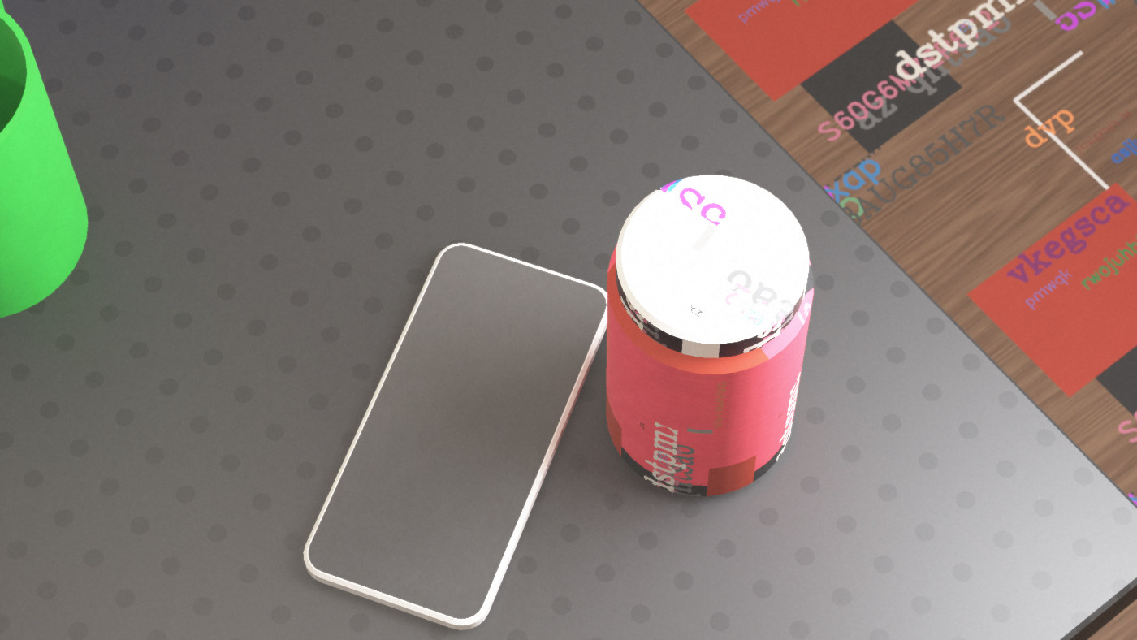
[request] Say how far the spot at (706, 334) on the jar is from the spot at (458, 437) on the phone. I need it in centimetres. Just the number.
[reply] 15.7
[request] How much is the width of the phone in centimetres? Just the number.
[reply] 7.7
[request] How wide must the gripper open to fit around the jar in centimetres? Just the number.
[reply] 7.3
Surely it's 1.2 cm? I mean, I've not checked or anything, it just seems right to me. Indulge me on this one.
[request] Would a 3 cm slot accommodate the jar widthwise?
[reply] No
